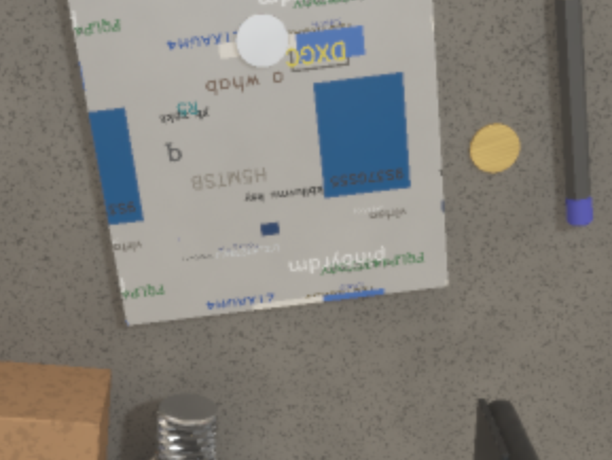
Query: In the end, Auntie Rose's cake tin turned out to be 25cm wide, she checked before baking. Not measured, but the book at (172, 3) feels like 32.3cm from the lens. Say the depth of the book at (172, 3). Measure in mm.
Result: 384 millimeters
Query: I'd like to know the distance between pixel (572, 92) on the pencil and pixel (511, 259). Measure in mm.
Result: 75 millimeters
